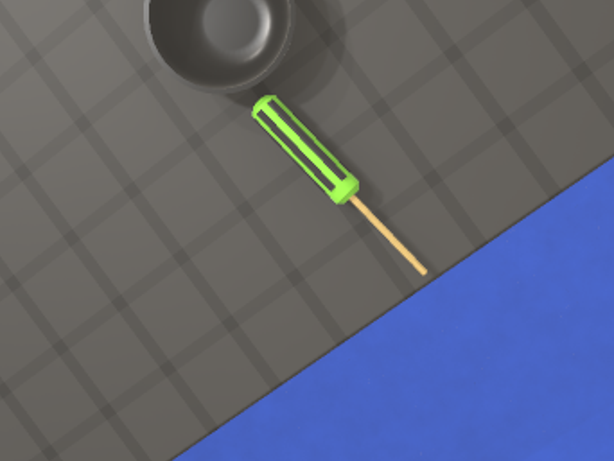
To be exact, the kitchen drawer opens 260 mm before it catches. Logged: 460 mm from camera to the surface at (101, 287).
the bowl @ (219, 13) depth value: 414 mm
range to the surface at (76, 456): 482 mm
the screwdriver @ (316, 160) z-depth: 402 mm
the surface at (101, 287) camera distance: 460 mm
